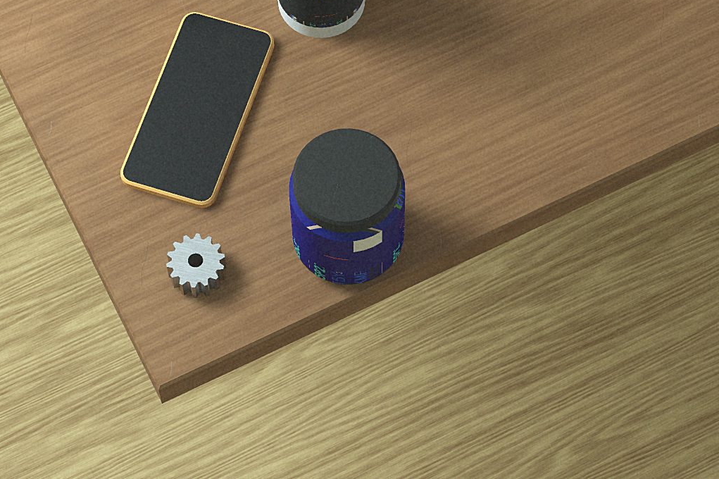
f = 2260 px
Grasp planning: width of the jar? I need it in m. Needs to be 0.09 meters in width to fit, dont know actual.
0.07
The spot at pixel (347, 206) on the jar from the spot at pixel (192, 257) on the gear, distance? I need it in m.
0.14
